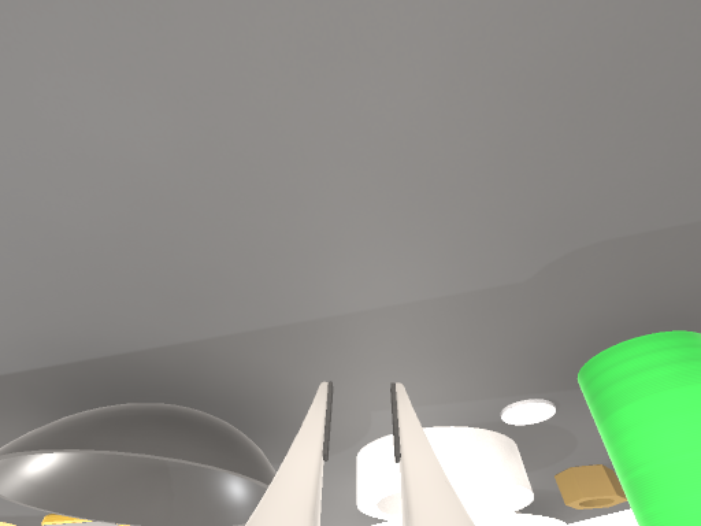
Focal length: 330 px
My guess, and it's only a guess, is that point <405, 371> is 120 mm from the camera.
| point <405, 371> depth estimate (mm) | 140 |
